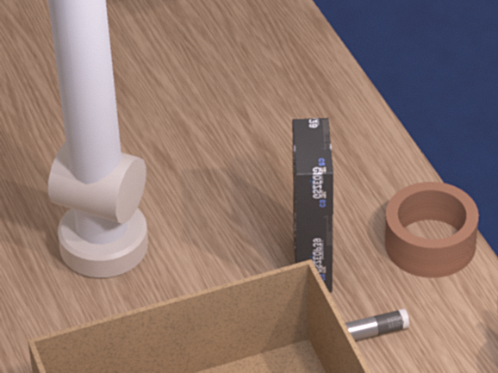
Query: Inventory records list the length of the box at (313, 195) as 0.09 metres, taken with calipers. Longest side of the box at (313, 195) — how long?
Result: It's 0.09 metres long.
